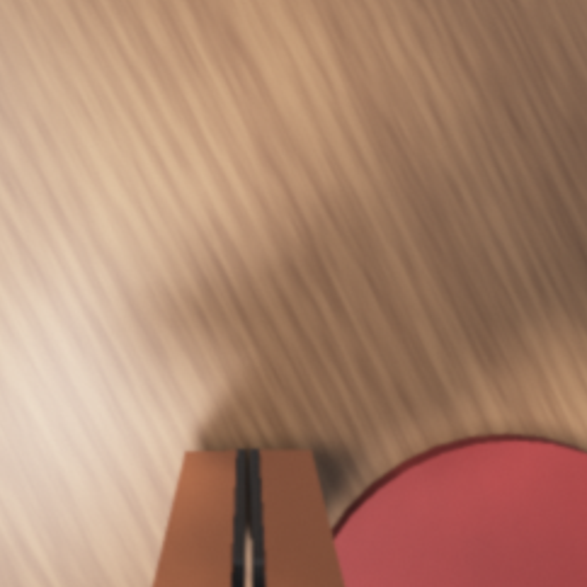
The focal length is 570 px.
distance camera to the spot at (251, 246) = 128 millimeters.
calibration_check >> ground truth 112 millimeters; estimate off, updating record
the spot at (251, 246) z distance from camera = 112 millimeters.
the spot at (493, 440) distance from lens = 122 millimeters.
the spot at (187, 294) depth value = 112 millimeters.
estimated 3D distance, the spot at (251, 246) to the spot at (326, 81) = 36 millimeters.
